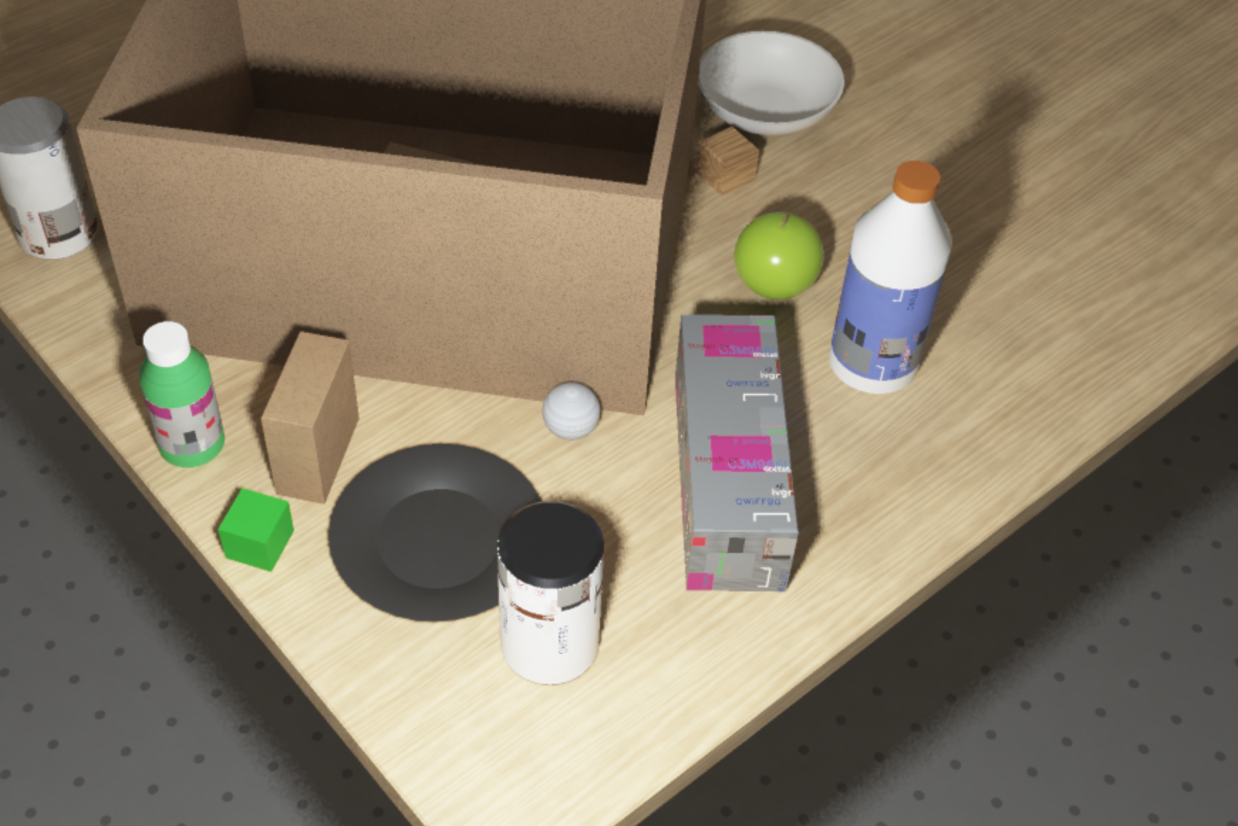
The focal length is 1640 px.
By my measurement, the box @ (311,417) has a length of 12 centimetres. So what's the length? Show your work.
Physical span = 12.0 cm (your figure)
So the length is 12.0 cm.
